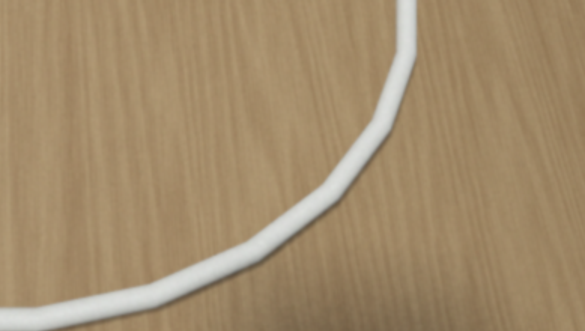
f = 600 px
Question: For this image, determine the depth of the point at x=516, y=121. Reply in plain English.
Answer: The z-distance from the camera to the point at x=516, y=121 is 162 mm.

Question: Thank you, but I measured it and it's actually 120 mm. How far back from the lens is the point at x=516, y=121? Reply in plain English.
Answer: Seen from the camera, the point at x=516, y=121 lies at a depth of 120 mm.

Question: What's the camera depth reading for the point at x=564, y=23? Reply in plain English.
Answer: The camera sees the point at x=564, y=23 at a depth of 128 mm.

